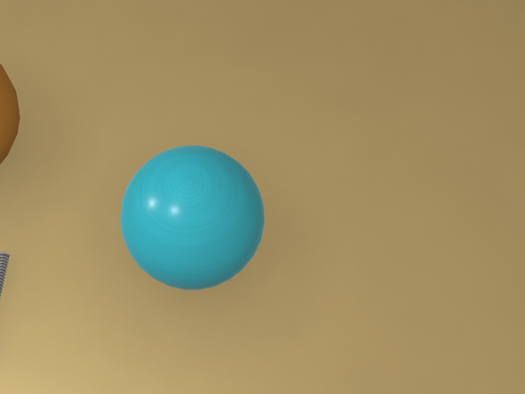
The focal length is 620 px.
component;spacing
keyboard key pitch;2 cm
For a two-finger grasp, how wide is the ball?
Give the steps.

Depth ≈ 23.4 cm
Opposite edges: (141, 268), (243, 167)
Size in pixels = √((243 - 141)² + (268 - 167)²) = 144 px
Actual size = depth × size in pixels / focal length = 23.4 × 144 / 620 = 5.4 cm
